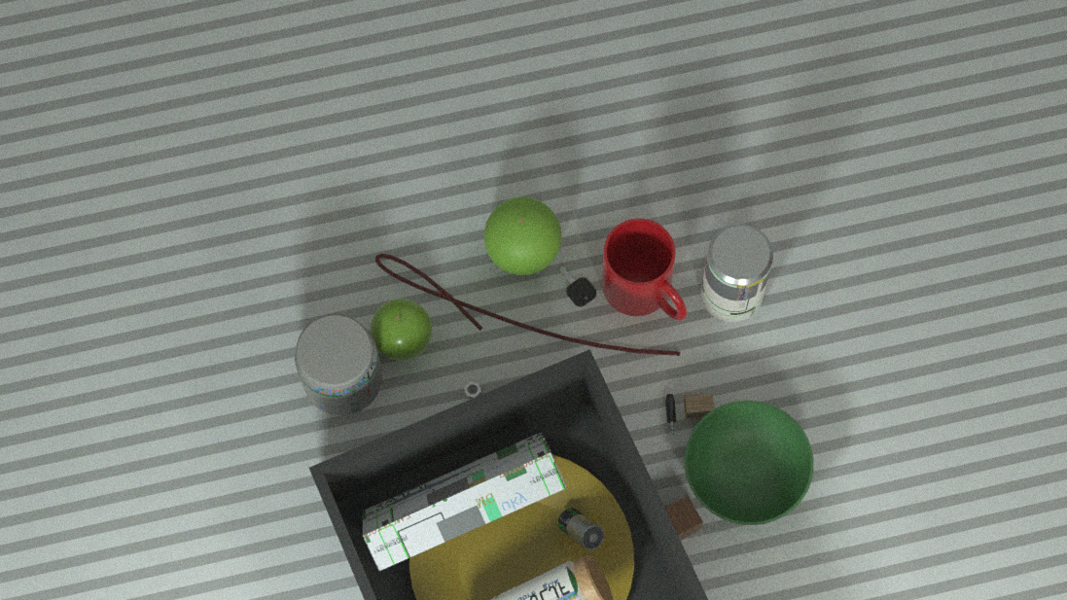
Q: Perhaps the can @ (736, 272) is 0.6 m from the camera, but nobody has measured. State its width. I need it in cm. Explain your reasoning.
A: Distance ≈ 213.4 cm
Opposite edges: (705, 265), (766, 280)
Apparent size = √((766 - 705)² + (280 - 265)²) = 63 px
Focal length ≈ 2120 px
Real size = distance · apparent size / focal length = 213.4 · 63 / 2120 = 6.3 cm
